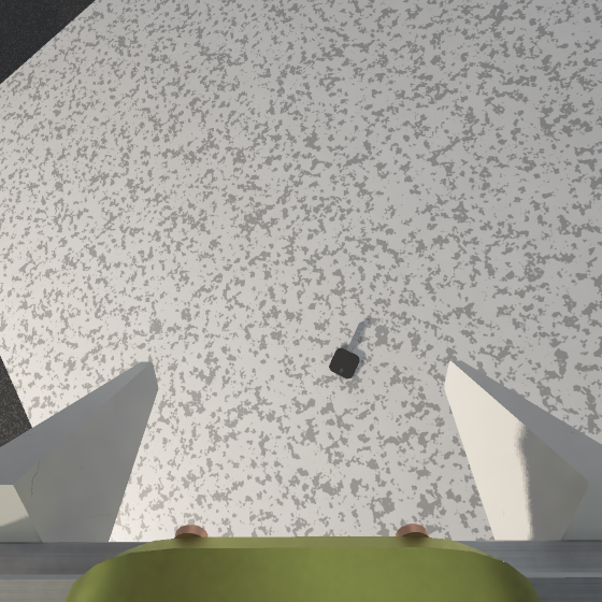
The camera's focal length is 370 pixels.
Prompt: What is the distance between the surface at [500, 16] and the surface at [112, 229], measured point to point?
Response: About 47.9cm

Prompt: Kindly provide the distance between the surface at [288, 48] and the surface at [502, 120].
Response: About 25.2cm

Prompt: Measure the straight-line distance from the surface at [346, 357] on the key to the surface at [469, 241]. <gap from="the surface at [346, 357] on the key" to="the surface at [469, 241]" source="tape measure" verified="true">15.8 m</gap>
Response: It looks closer to 15.8cm, so I'd double-check that 15.8 m.

